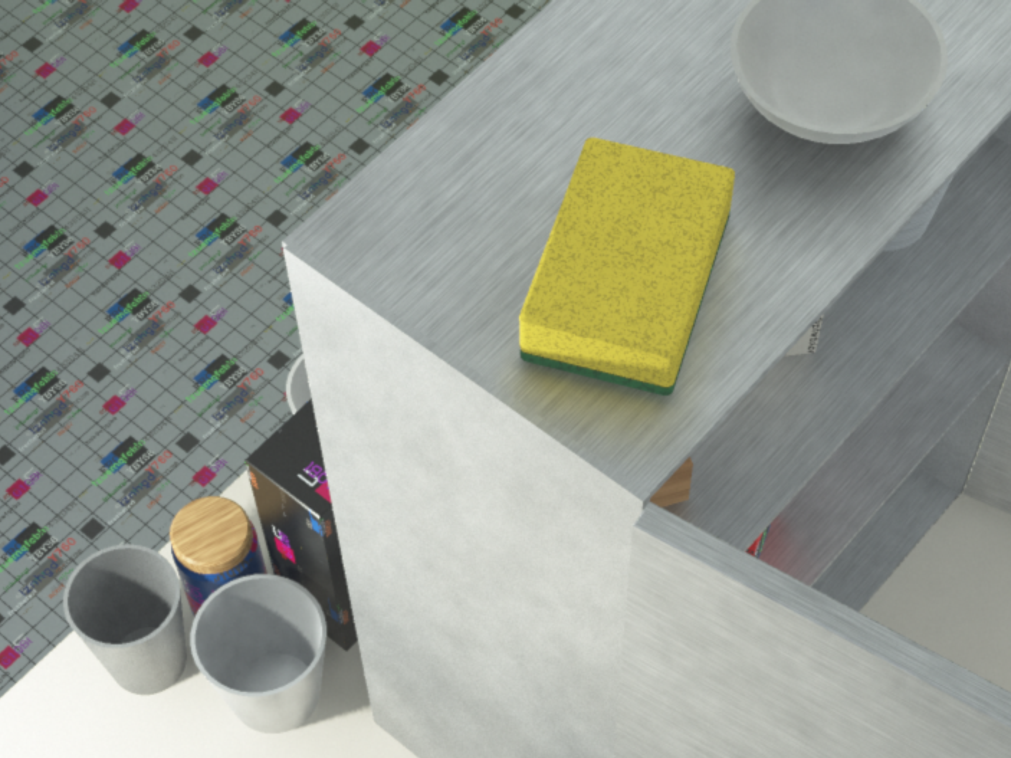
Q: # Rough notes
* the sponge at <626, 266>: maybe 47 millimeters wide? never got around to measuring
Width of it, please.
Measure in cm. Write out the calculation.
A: Depth ≈ 83.7 cm
Edges: (548, 239), (706, 289)
Size in pixels = sqrt((706 - 548)^2 + (289 - 239)^2) = 166 px
Focal length ≈ 1920 px
Actual size = depth * size in pixels / focal length = 83.7 * 166 / 1920 = 7.2 cm
